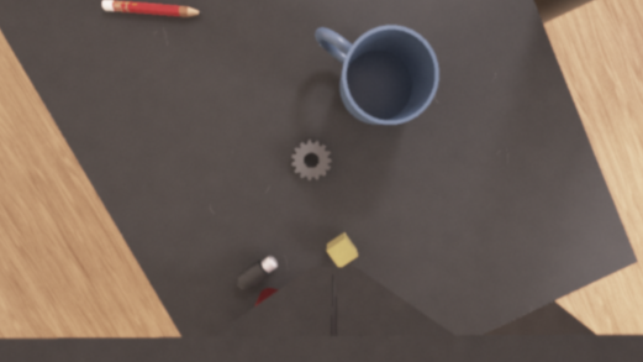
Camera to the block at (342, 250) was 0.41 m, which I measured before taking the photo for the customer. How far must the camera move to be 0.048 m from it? 0.362 m
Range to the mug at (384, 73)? 0.402 m
